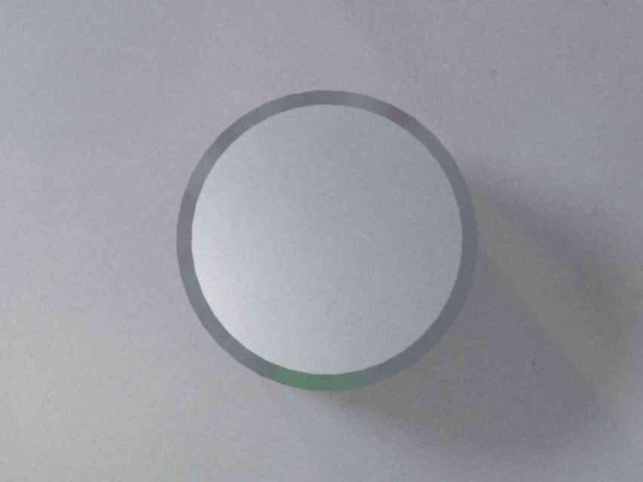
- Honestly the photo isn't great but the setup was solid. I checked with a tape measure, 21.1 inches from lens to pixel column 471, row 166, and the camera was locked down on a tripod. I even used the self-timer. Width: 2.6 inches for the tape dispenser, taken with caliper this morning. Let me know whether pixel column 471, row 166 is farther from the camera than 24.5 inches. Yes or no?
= no
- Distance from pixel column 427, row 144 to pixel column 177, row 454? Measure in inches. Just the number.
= 4.8
